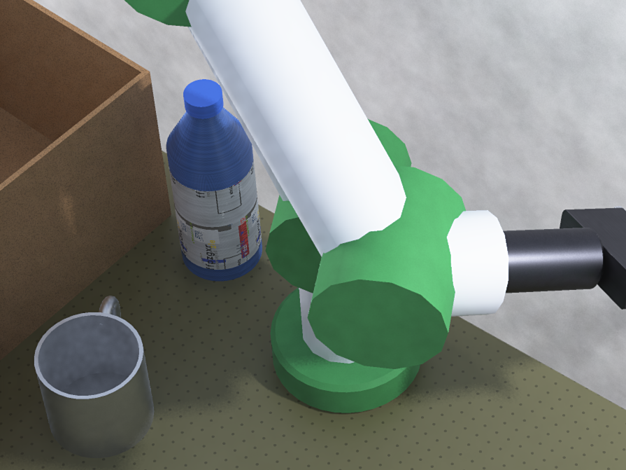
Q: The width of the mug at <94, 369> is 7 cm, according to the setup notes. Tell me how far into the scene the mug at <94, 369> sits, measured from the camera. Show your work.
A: Real size = 7.0 cm, as given
Edges: (41, 393), (146, 367)
Apparent size = sqrt((146 - 41)^2 + (393 - 367)^2) = 108 px
Focal length ≈ 2000 px
Depth = focal length * real size / apparent size = 2000 * 7.0 / 108 = 129.6 cm
